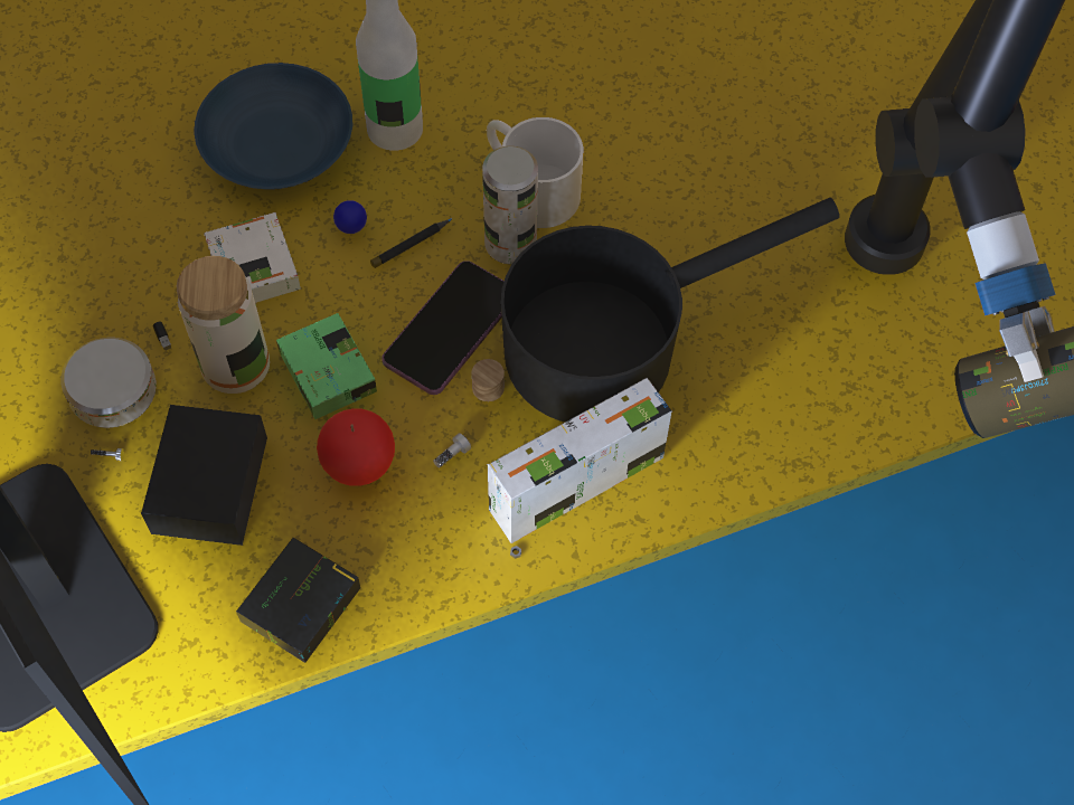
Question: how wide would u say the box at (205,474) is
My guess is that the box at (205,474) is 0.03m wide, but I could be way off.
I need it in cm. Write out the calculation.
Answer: Depth ≈ 148.2 cm
Edge pixels: (155, 462), (255, 486)
Apparent size = √((255 - 155)² + (486 - 462)²) = 103 px
Focal length ≈ 1620 px
True size = depth · apparent size / focal length = 148.2 · 103 / 1620 = 9.4 cm
